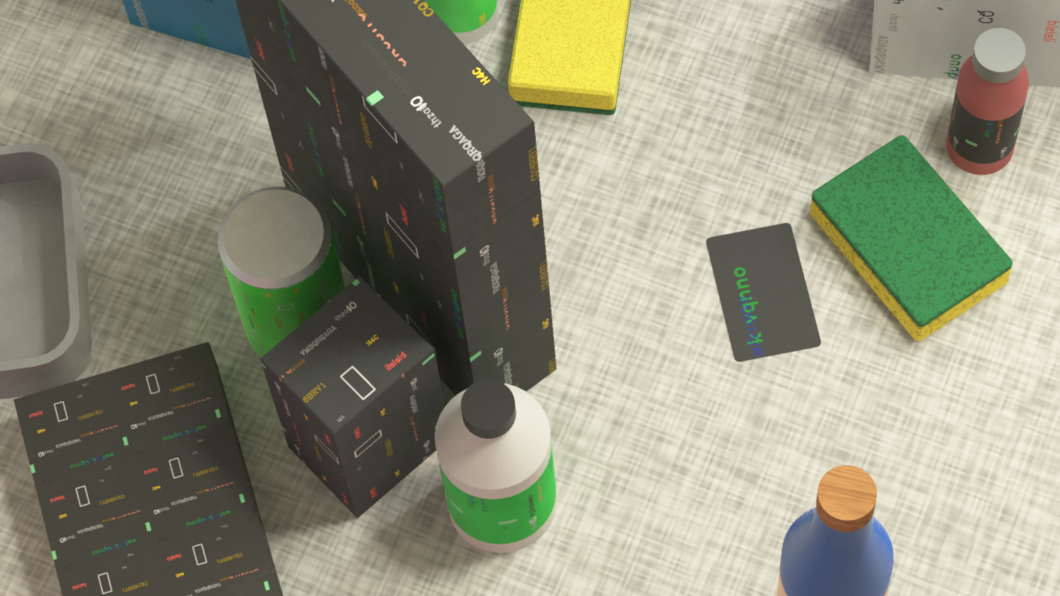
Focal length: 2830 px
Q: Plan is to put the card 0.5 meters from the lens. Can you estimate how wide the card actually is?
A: 0.05 meters
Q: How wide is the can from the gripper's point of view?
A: 0.06 meters
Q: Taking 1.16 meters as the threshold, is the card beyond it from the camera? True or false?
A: true
